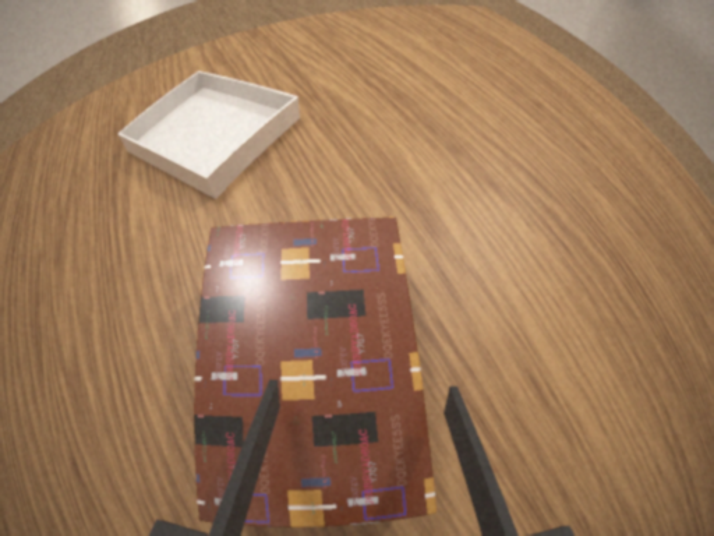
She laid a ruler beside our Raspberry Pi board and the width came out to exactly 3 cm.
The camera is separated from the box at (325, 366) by 14.6 cm.
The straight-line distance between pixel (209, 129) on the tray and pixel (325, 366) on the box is 26.9 cm.
